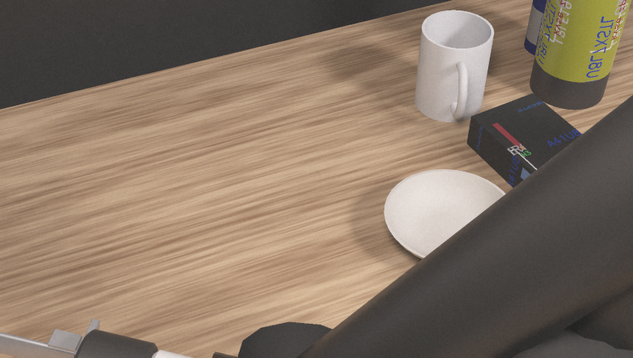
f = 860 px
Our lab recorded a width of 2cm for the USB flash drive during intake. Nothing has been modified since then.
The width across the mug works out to 7.7cm.
